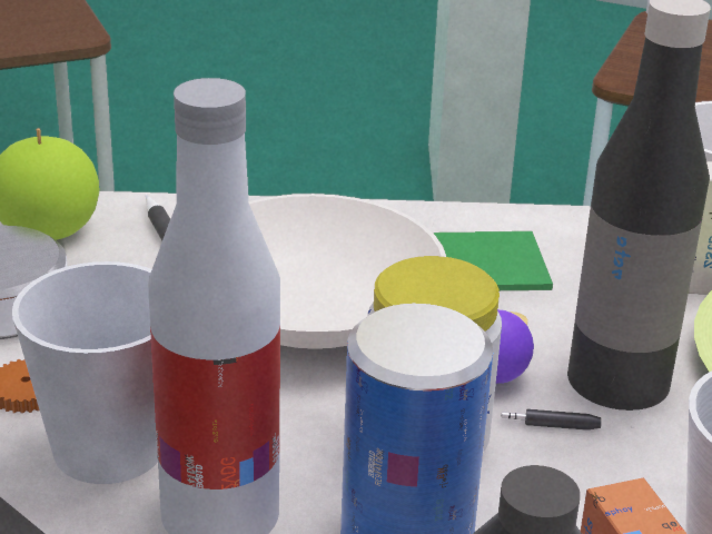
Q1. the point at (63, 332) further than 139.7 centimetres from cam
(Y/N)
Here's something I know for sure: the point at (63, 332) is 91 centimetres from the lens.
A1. N

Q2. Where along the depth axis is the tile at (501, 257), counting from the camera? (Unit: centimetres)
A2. Around 114.3 centimetres

